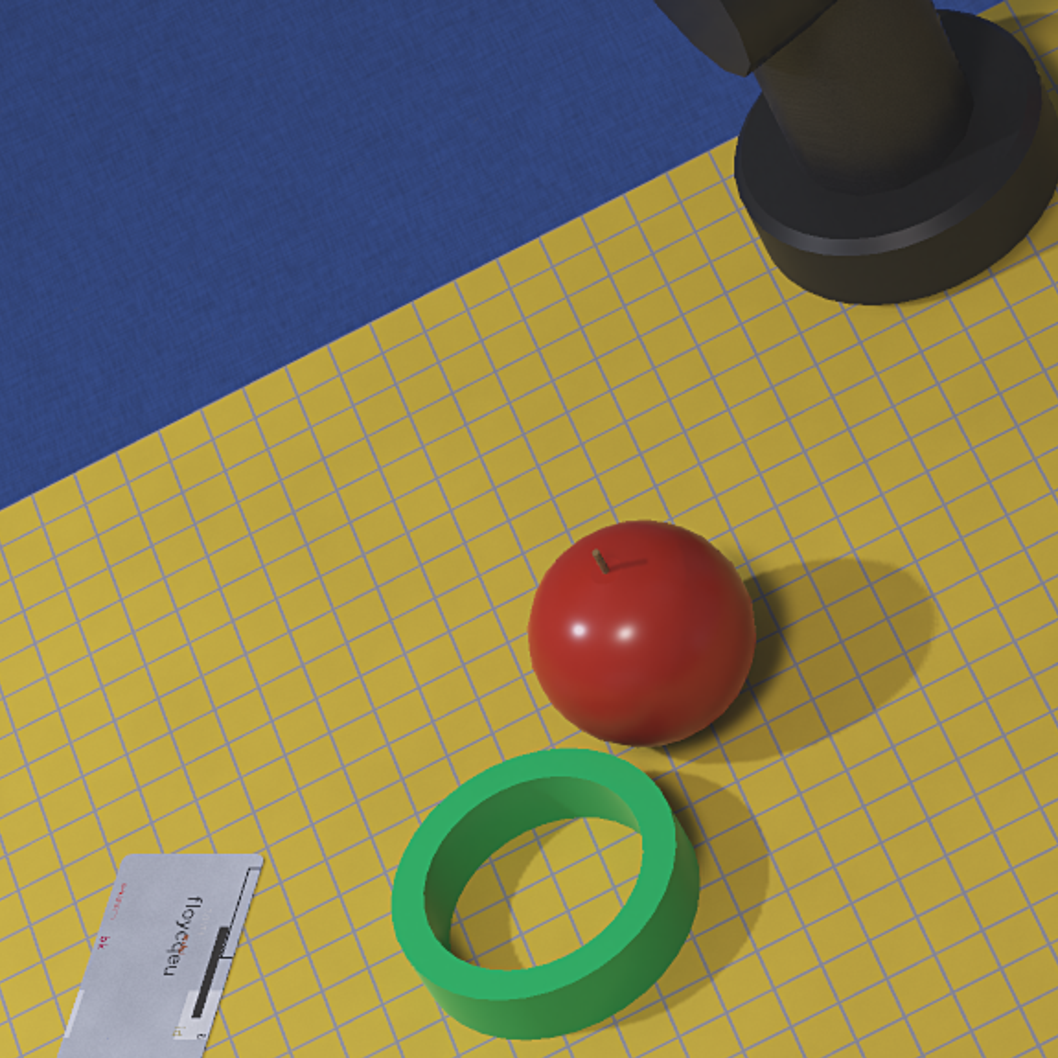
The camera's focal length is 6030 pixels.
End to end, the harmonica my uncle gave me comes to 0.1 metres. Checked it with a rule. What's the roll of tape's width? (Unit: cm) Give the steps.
Depth ≈ 195.3 cm
Opposite edges: (417, 971), (674, 817)
Apparent span = √((674 - 417)² + (971 - 817)²) = 300 px
Actual span = depth × apparent span / focal length = 195.3 × 300 / 6030 = 9.7 cm
